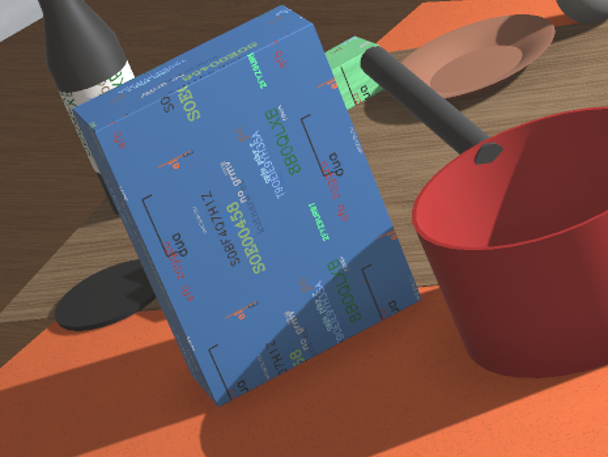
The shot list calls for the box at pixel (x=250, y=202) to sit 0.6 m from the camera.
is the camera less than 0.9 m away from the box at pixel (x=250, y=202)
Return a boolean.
False
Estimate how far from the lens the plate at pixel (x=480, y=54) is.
1.9 m.
